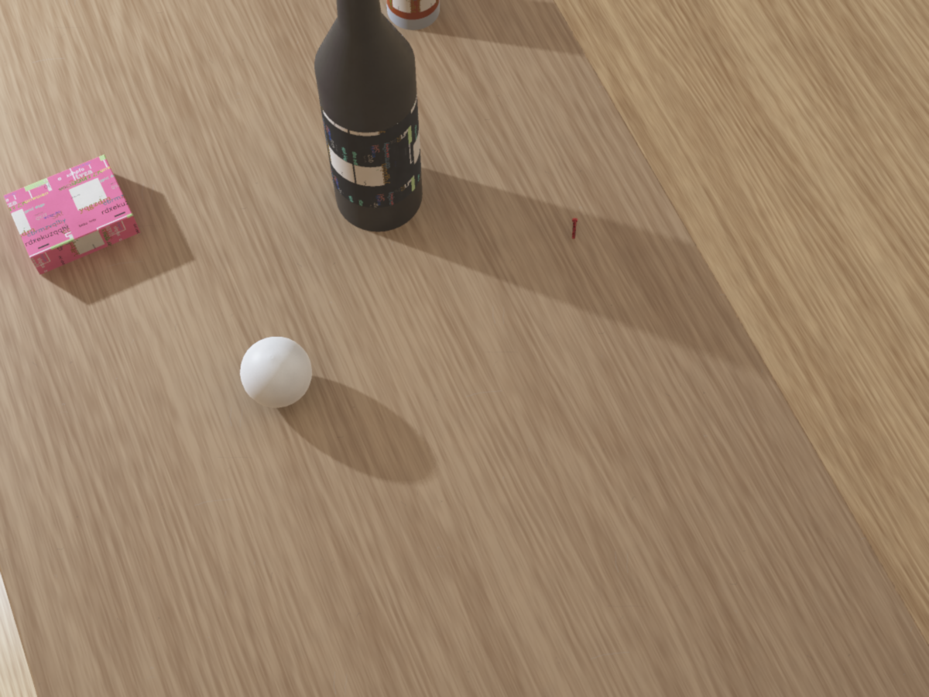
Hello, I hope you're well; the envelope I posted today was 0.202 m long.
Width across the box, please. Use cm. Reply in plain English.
9 cm wide.

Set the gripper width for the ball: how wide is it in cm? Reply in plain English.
Just about 5.6 cm.

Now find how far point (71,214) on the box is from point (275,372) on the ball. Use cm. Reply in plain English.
That's roughly 24.3 cm.

